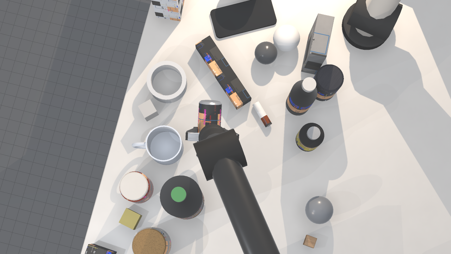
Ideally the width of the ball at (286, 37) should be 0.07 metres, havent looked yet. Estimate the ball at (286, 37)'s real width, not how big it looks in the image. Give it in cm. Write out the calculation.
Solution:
Distance ~ 169.7 cm
Opposite edges: (273, 37), (300, 37)
Apparent size = 300 - 273 = 27 px
Focal length ~ 690 px
Actual size = distance * apparent size / focal length = 169.7 * 27 / 690 = 6.6 cm
